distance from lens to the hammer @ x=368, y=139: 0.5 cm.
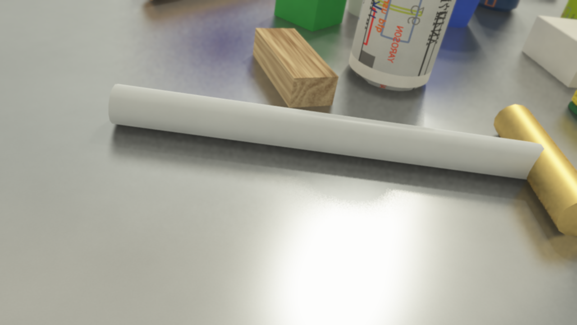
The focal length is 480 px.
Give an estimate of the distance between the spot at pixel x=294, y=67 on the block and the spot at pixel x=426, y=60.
11.4 cm.

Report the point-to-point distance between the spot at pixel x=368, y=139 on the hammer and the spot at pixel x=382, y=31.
12.1 cm.

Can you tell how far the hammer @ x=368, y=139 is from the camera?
Roughly 29.5 cm. The 0.5 cm figure must have the wrong number or unit.

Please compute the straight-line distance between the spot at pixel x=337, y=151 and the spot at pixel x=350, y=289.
10.3 cm.

